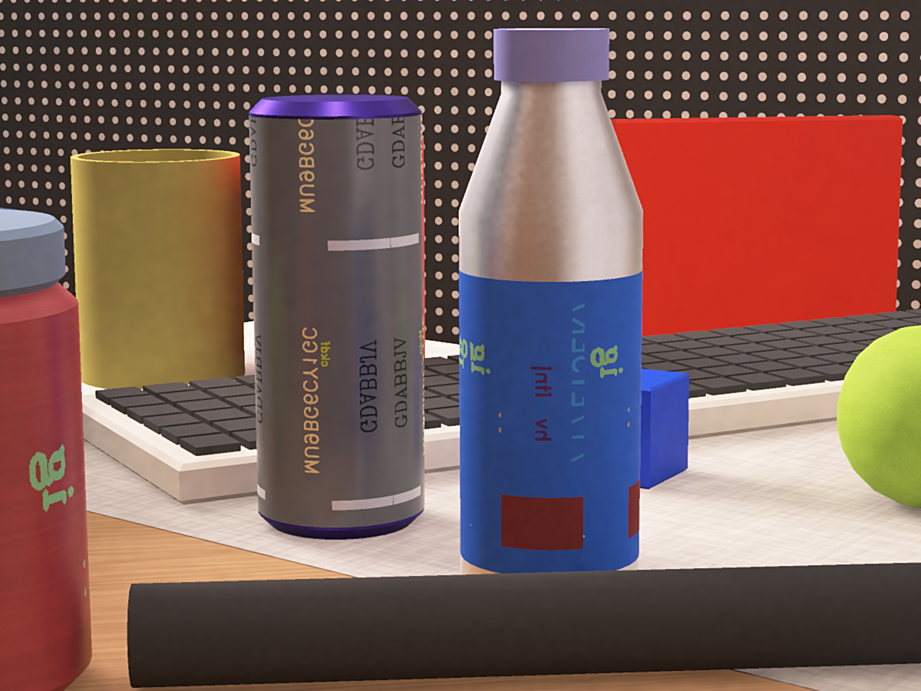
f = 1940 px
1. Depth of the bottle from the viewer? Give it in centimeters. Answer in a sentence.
It's 49.4 cm away.
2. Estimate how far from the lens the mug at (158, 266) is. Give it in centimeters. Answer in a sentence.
The camera is 81.9 cm from the mug at (158, 266).
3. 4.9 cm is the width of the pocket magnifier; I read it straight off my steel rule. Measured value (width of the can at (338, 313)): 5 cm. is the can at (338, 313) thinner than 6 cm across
yes
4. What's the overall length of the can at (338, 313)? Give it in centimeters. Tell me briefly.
13 cm end to end.
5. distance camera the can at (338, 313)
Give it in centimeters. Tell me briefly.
55.8 cm.
